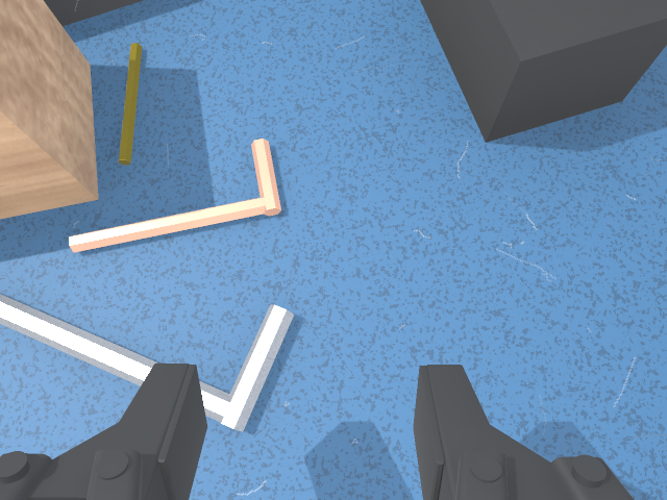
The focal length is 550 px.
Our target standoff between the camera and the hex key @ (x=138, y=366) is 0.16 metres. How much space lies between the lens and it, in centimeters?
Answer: 14.6
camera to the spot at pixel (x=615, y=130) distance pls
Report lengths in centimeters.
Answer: 16.9
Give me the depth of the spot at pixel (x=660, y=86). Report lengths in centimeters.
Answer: 17.3
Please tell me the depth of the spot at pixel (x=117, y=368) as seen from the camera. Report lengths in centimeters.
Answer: 14.6
